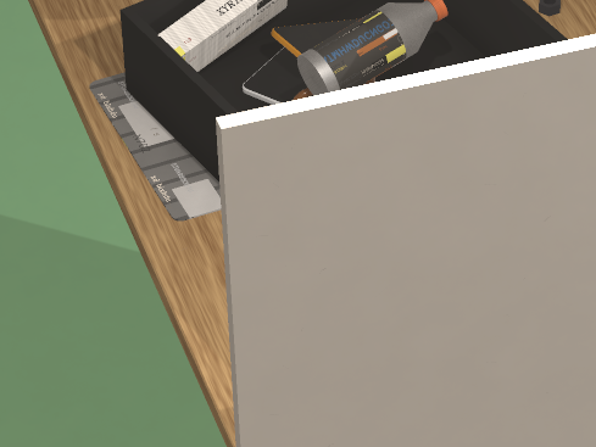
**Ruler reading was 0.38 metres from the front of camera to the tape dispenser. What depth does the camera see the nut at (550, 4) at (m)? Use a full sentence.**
Relative to the camera, the nut at (550, 4) sits at a depth of 5.2 metres.

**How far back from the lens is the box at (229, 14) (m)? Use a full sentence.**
The box at (229, 14) sits 4.99 metres from the camera.

